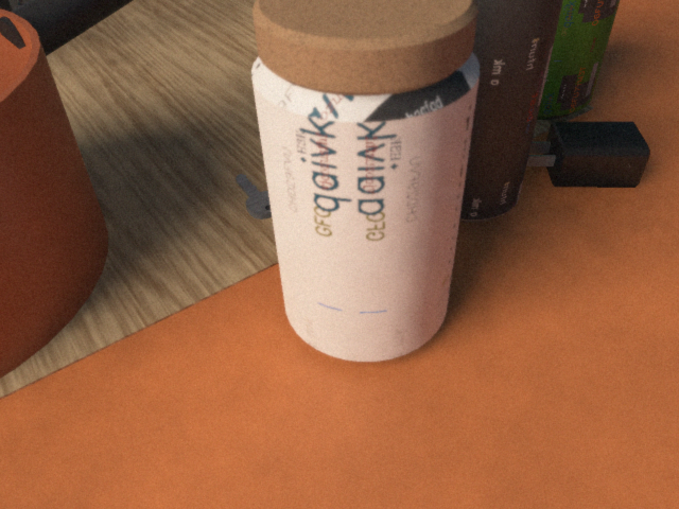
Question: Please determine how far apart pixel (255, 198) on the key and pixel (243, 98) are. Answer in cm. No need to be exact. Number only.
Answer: 12

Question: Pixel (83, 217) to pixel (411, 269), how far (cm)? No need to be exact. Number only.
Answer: 15

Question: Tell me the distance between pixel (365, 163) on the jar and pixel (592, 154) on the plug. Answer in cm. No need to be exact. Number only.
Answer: 18

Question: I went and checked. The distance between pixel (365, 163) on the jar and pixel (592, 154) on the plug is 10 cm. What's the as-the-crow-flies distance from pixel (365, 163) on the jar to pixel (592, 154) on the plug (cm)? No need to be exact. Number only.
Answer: 10

